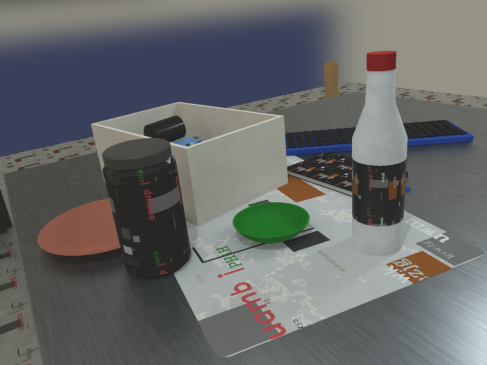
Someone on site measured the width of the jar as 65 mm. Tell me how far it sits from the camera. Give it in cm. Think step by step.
Actual size = 6.5 cm (from the question)
Edges: (113, 216), (182, 200)
Size in pixels = √((182 − 113)² + (216 − 200)²) = 71 px
Focal length ≈ 420 px
Depth = focal length × actual size / size in pixels = 420 × 6.5 / 71 = 38.5 cm
